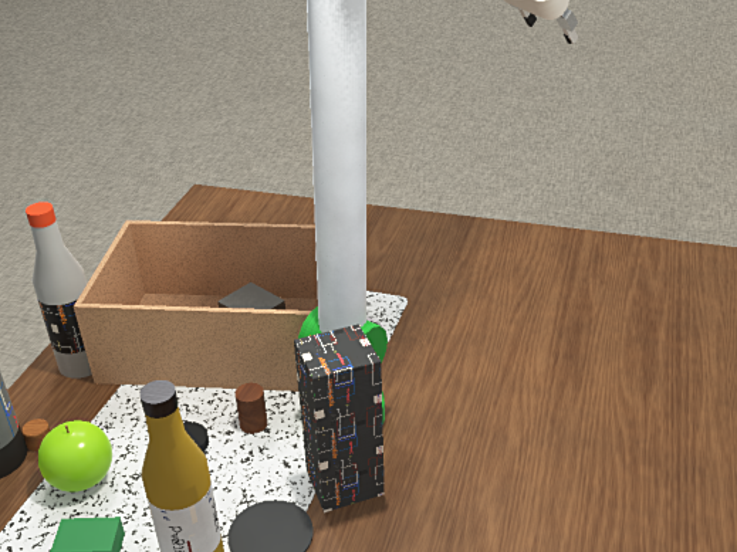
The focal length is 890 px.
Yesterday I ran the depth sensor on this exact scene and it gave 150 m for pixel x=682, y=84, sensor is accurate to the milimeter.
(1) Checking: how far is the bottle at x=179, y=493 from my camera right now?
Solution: 30.8 in or so.
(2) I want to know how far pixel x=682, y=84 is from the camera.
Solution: Roughly 146.7 in. The 150 m figure must have the wrong number or unit.
